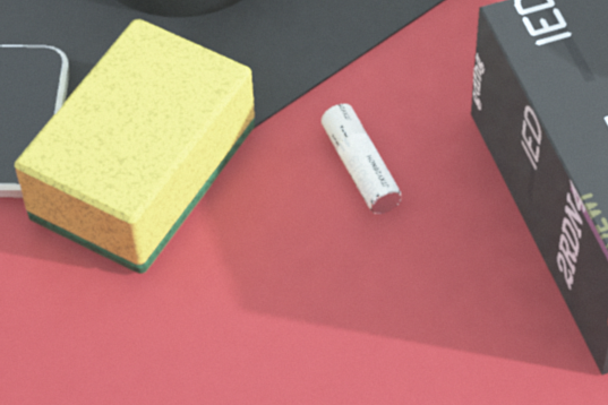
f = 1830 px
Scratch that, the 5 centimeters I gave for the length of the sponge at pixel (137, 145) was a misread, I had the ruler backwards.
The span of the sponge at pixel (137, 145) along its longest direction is 10 centimeters.
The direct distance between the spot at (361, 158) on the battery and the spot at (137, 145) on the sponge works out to 9 centimeters.
